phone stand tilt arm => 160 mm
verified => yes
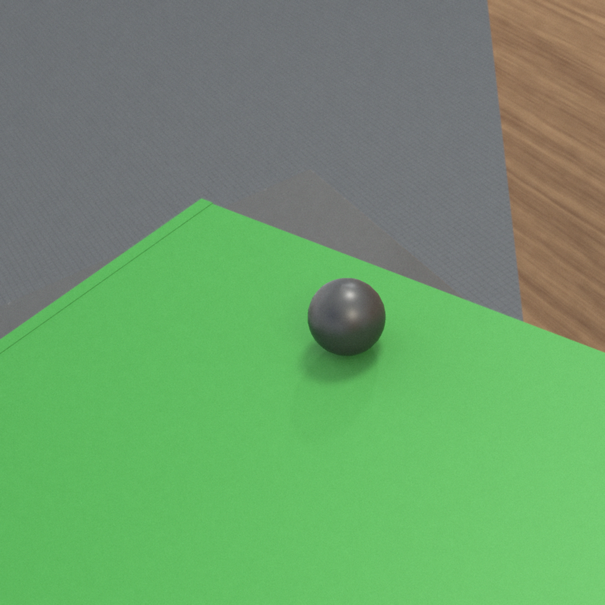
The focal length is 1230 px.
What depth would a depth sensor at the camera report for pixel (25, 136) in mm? 3318 mm.
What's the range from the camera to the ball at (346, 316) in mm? 604 mm.
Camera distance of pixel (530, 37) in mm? 1213 mm.
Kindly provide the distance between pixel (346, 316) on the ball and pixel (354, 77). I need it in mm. 2678 mm.
